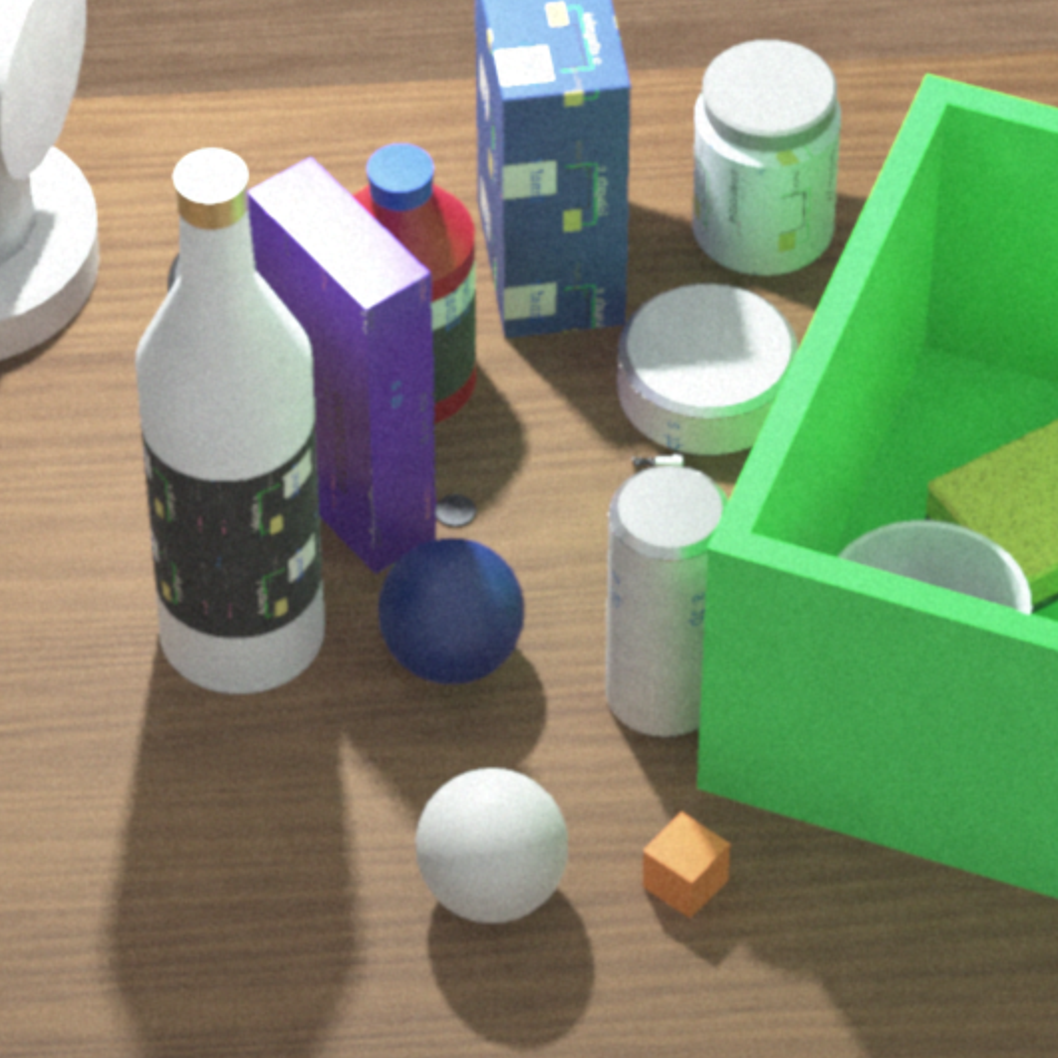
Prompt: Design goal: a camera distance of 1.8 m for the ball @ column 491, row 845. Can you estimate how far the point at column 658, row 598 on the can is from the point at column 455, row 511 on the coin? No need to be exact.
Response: They're about 0.2 m apart.

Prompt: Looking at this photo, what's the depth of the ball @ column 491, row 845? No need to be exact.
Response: It's 2.2 m away.

